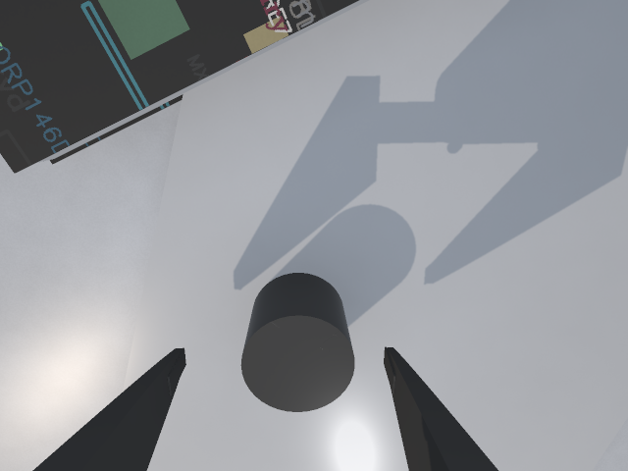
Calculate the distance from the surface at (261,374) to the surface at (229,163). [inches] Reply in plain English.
My estimate is 3.4in.
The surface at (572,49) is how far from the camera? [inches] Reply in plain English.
Somewhere near 6.2in.
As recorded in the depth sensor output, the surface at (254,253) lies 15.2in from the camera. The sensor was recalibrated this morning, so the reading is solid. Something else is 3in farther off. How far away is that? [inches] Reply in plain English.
That comes to 18.2in.
